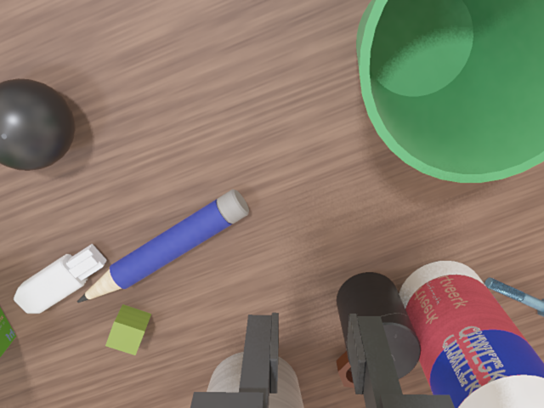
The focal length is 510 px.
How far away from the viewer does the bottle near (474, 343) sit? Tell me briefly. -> The bottle near (474, 343) sits about 212 millimeters away.
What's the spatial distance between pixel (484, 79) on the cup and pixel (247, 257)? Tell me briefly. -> 144 millimeters
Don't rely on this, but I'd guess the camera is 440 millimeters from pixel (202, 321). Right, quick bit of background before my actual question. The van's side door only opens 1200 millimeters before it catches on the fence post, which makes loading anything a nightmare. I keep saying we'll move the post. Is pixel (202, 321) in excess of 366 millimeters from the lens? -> no
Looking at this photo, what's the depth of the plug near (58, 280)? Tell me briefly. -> Roughly 265 millimeters from the viewpoint.
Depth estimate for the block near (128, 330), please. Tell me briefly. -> Around 272 millimeters.
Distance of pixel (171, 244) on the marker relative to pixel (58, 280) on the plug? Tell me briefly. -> They're about 63 millimeters apart.
